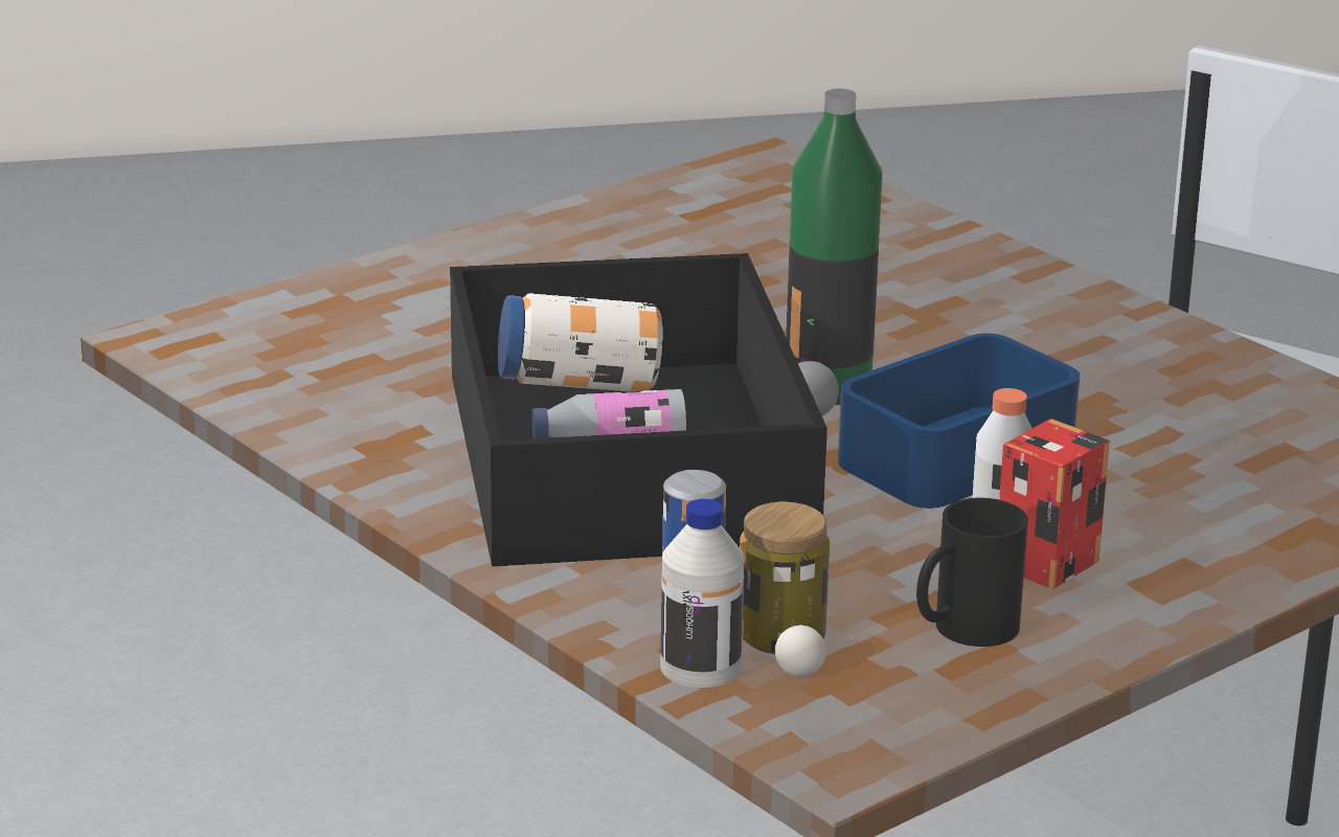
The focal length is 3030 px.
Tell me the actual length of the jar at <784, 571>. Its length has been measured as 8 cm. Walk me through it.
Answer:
True size = 8.0 cm (as stated)
Answer: 8.0 cm
